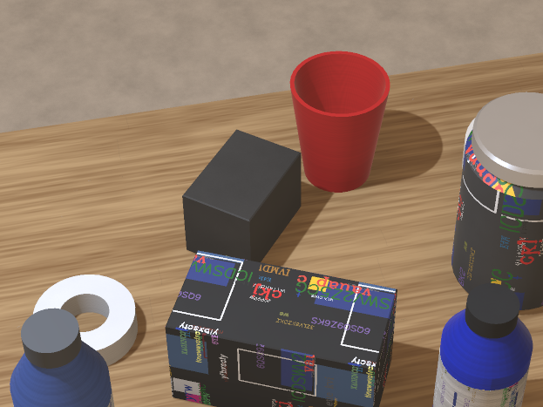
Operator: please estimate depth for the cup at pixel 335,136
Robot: 93.6 centimetres
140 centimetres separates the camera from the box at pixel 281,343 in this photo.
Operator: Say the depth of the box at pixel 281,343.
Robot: 140 centimetres
